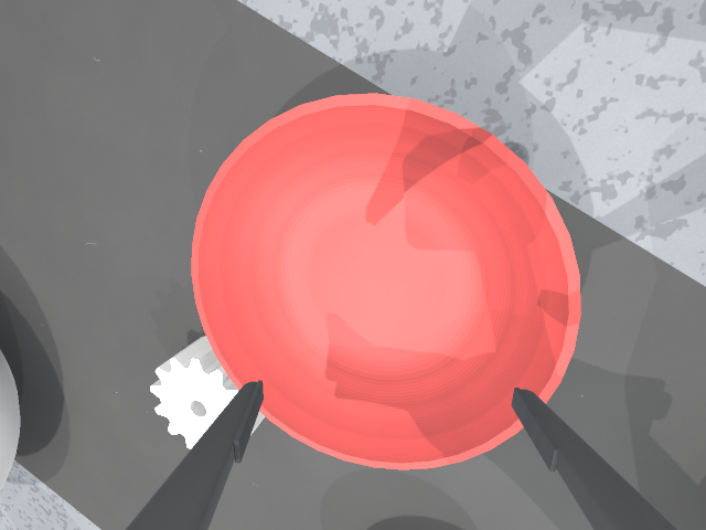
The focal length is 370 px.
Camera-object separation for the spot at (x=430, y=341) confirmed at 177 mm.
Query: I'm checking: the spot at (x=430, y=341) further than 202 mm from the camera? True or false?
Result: False.
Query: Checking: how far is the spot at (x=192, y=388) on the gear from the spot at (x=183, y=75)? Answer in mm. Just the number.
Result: 161
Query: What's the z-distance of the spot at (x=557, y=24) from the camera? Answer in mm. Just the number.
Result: 133
